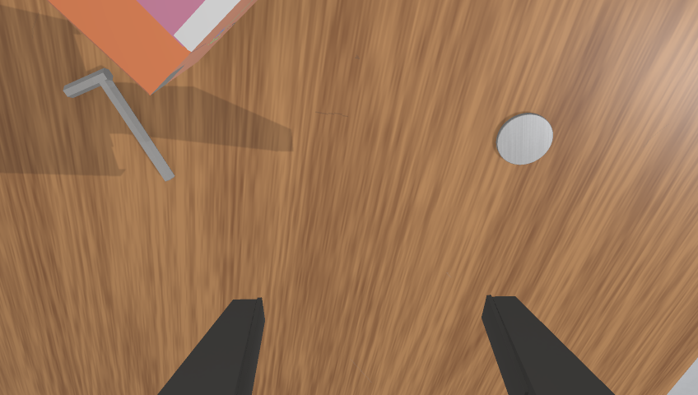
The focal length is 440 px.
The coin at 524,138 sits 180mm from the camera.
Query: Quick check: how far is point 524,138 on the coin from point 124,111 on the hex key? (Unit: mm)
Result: Straight line: 162mm.
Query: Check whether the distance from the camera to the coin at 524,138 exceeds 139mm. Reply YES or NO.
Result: YES
